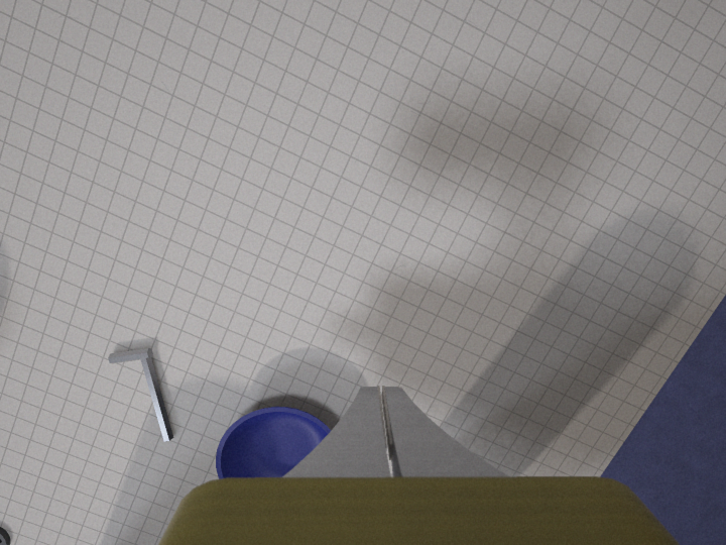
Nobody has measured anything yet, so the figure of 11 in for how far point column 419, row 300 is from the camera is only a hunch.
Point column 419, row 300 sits 10 in from the camera.
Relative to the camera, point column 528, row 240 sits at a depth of 10 in.
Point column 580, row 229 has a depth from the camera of 10 in.
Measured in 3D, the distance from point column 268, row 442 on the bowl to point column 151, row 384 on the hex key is 3 in.
